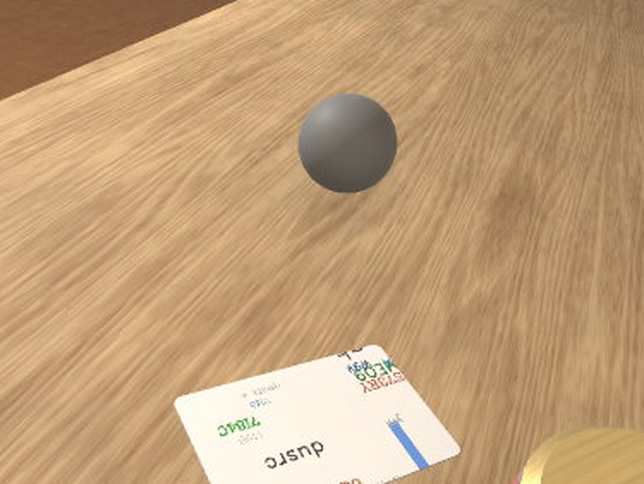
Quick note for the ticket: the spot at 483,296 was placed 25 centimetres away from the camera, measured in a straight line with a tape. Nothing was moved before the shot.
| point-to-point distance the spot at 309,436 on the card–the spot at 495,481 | 5.1 centimetres |
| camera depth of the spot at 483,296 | 25 centimetres |
